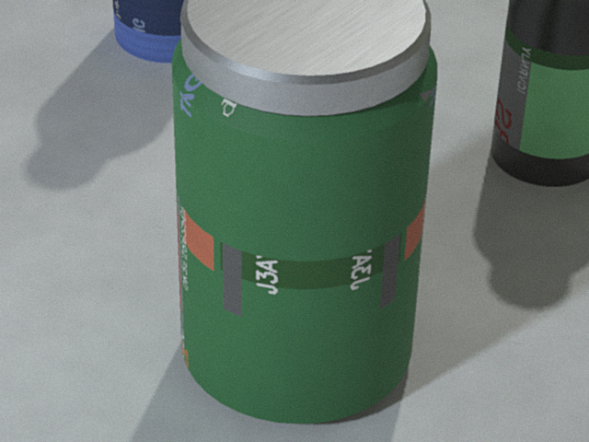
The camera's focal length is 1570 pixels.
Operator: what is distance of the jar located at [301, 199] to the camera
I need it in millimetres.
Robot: 481 millimetres
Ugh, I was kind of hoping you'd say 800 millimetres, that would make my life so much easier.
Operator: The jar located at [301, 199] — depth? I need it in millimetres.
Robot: 481 millimetres
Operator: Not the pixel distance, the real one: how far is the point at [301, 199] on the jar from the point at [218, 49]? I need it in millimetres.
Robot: 53 millimetres
